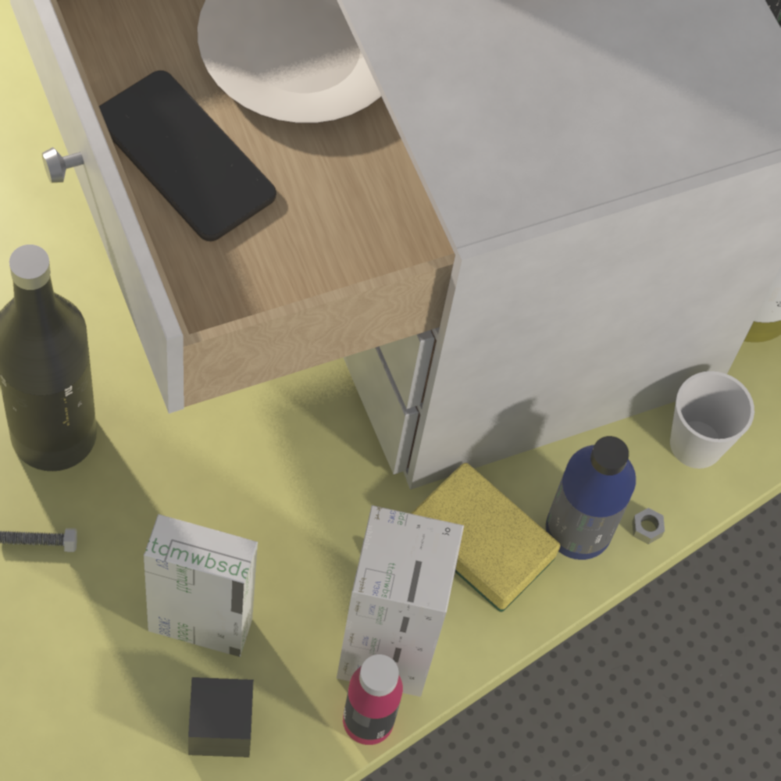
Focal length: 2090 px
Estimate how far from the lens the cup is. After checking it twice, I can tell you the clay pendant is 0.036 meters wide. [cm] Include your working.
Real size: about 8.8 cm
Endpoints: (672, 450), (740, 382)
Size in pixels = sqrt((740 - 672)^2 + (450 - 382)^2) = 96 px
Distance = focal length * real size / size in pixels = 2090 * 8.8 / 96 = 191.6 cm
